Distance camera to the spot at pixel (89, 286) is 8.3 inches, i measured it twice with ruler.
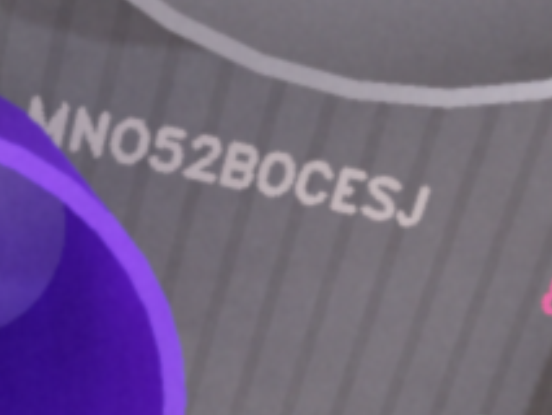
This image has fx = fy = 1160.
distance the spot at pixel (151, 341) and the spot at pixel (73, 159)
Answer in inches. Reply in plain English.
It comes to 3.3 inches.
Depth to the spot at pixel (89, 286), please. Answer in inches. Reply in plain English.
It's 8.3 inches away.
